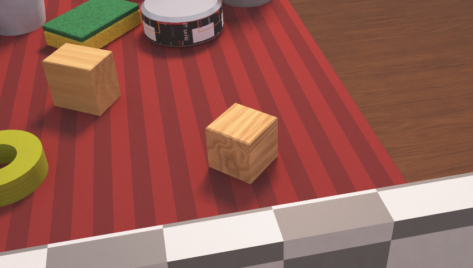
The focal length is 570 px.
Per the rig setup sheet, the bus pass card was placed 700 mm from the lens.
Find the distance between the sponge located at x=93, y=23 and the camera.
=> Looks like 584 mm.
